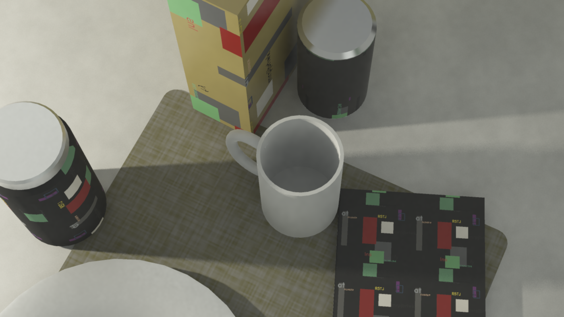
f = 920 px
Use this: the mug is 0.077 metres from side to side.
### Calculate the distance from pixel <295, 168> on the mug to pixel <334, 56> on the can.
0.13 metres.

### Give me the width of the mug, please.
0.077 metres.

